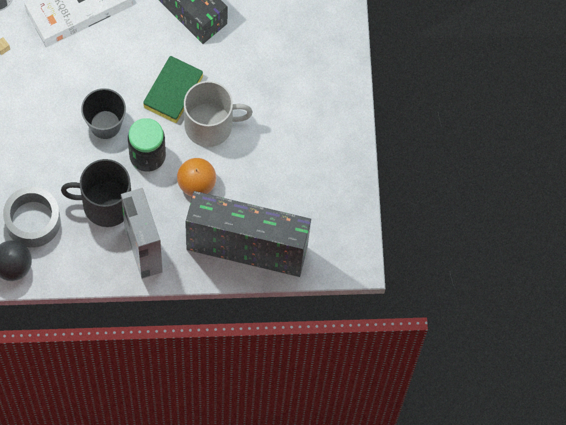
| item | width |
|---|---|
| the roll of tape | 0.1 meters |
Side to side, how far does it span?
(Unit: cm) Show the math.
True size = 10.0 cm, as given
No estimate is needed, so the answer is 10.0 cm.
